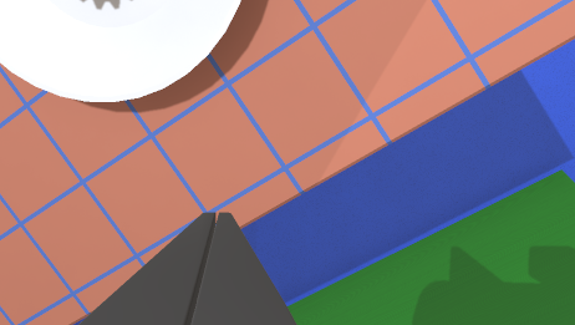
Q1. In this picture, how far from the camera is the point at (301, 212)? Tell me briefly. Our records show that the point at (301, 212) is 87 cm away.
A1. 87 cm.

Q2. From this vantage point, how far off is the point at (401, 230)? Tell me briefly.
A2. The depth is 85.1 cm.

